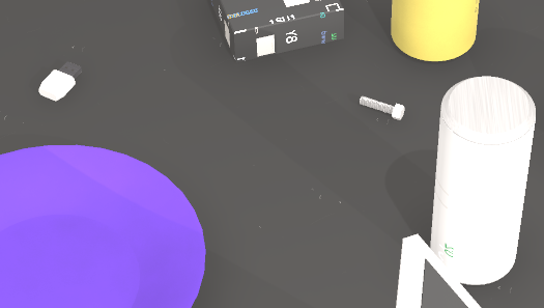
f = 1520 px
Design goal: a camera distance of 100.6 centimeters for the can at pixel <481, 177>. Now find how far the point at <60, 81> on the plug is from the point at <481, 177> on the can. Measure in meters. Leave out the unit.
0.334
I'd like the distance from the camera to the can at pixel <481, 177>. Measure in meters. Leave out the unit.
0.849
